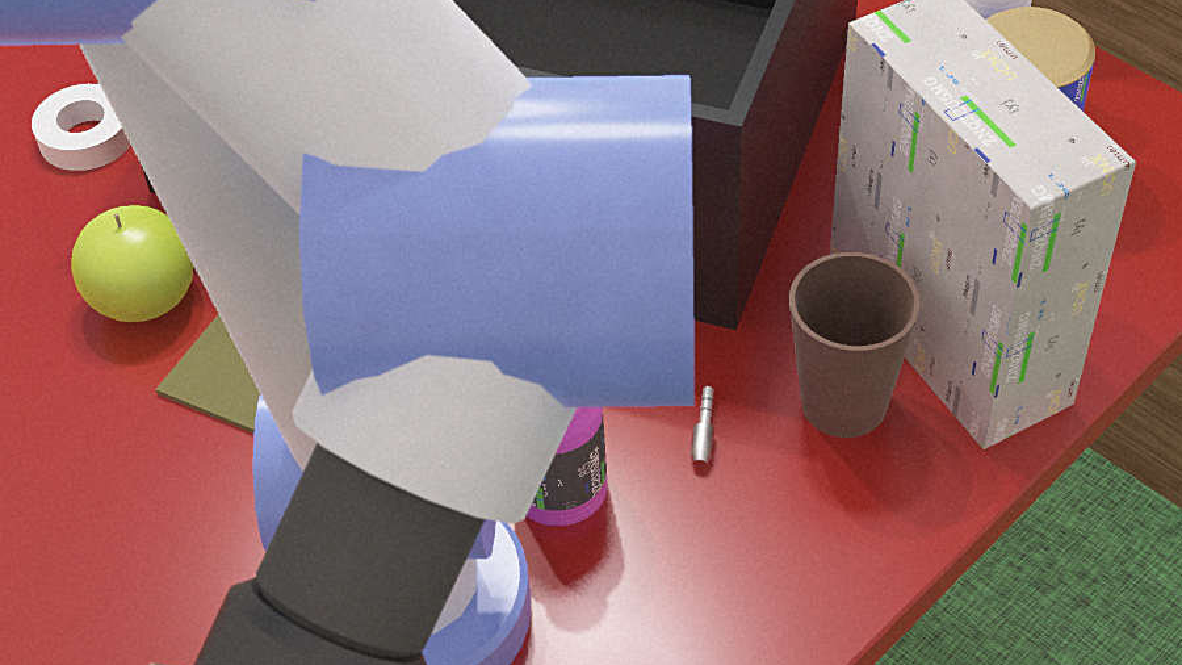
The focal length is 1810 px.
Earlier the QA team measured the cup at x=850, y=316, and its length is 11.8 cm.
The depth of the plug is 113.6 cm.
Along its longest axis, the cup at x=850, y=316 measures 11.8 cm.
